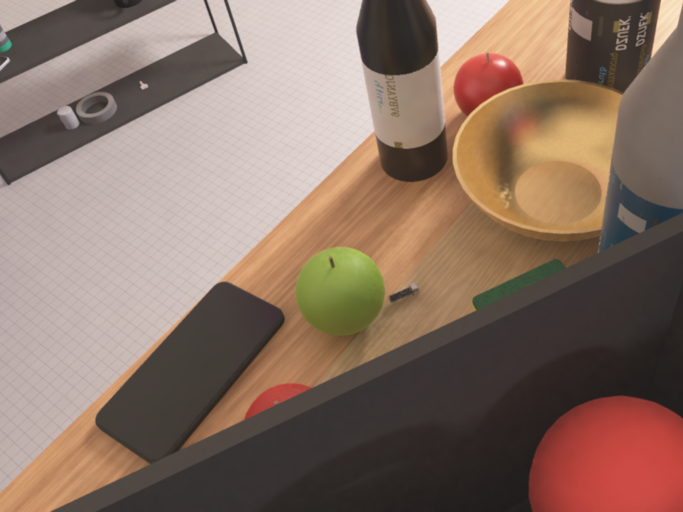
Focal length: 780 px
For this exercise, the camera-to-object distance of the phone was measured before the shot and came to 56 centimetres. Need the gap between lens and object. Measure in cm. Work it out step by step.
Distance from the camera ~ 56.0 cm (given)
Answer: 56.0 cm
